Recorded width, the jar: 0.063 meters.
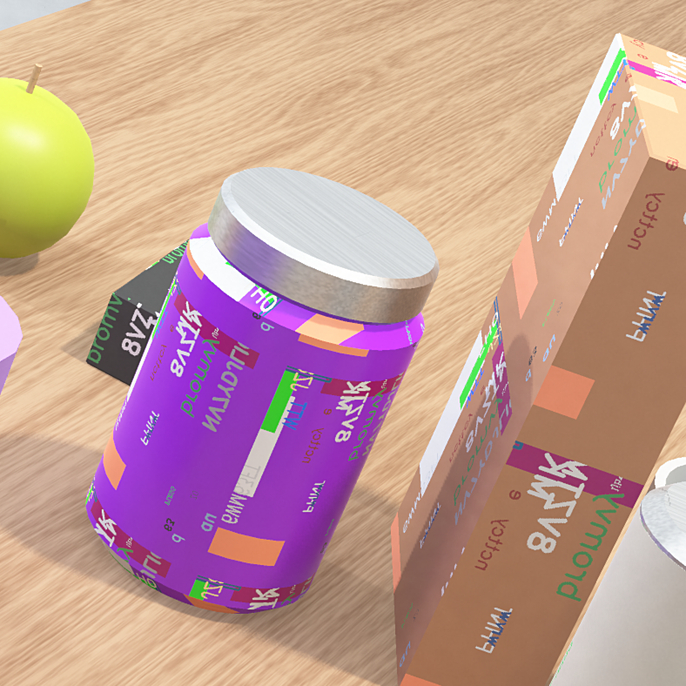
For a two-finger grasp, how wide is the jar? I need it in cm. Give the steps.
Actual span ≈ 6.3 cm (as stated)
Answer: 6.3 cm
